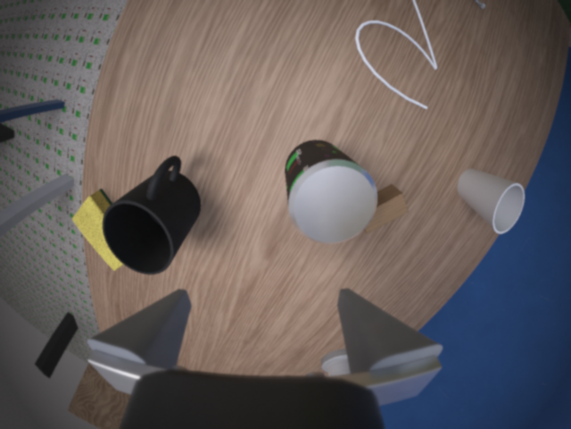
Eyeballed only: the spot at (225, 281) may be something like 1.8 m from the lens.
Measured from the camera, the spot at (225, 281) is 0.36 m away.
